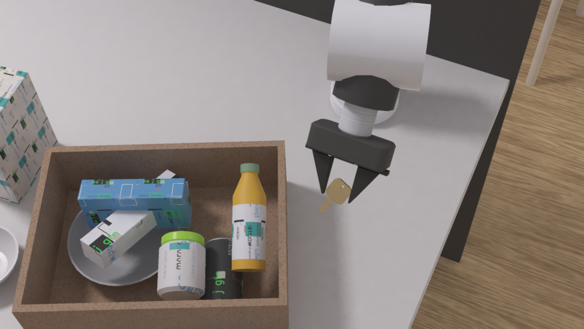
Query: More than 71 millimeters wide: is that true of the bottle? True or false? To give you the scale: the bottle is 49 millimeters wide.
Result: false
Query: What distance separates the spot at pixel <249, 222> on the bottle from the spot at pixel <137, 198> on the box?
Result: 173 millimeters
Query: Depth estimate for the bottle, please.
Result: 1149 millimeters
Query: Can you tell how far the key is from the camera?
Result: 921 millimeters
